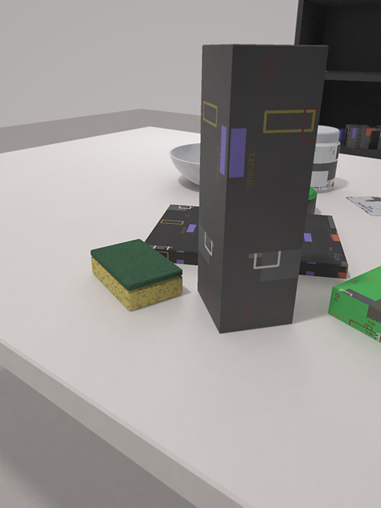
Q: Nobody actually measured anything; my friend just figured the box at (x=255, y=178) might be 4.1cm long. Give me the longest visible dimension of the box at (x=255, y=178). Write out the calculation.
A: Distance from the camera ≈ 31.4 cm
Edge pixels: (259, 327), (265, 44)
Size in pixels = √((265 - 259)² + (327 - 44)²) = 283 px
Focal length ≈ 430 px
Actual size = distance from the camera × size in pixels / focal length = 31.4 × 283 / 430 = 20.7 cm
